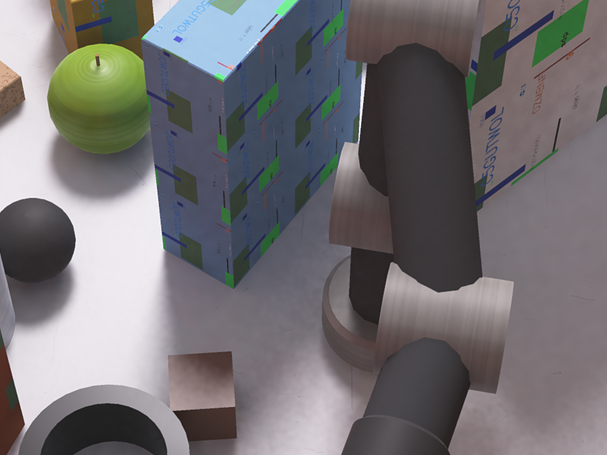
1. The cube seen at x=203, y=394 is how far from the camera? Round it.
approximately 41 inches
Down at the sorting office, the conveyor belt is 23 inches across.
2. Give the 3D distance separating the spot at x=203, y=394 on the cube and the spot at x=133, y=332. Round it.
approximately 4 inches
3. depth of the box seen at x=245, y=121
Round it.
approximately 40 inches
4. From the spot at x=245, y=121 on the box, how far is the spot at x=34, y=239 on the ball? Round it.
approximately 7 inches
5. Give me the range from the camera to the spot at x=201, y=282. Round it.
approximately 44 inches
